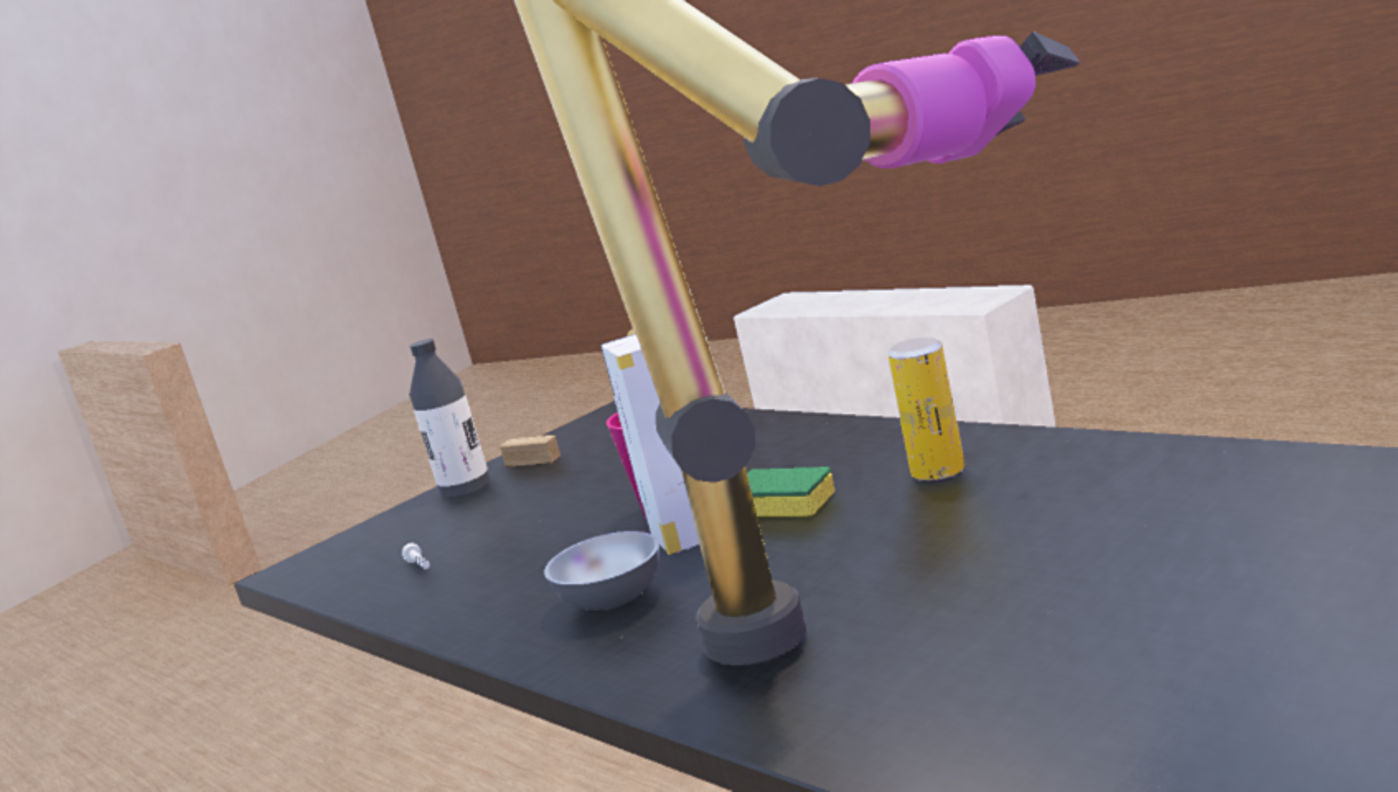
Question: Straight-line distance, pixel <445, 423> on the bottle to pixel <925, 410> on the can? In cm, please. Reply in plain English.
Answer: About 60.8 centimetres, straight-line.

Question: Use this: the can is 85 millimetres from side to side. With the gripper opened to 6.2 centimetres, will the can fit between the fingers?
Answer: Nope.

